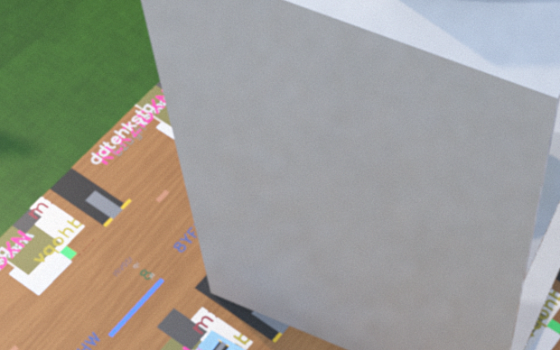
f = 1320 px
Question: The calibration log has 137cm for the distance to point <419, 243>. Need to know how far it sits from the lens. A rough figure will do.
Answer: 137cm

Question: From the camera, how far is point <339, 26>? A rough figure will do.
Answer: 113cm

